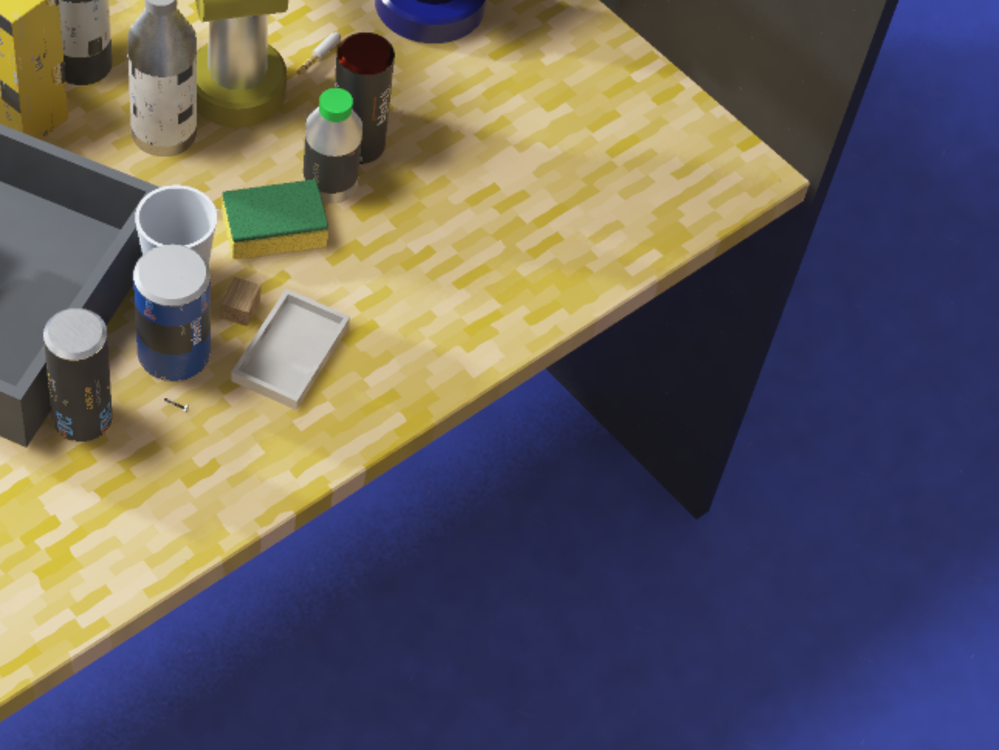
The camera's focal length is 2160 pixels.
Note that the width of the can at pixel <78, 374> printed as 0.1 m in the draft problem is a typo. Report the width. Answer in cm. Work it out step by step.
Depth ~ 181.6 cm
Edge pixels: (49, 376), (109, 373)
Size in the image = sqrt((109 - 49)**2 + (376 - 373)**2) = 60 px
Real size = depth * size in the image / focal length = 181.6 * 60 / 2160 = 5.0 cm
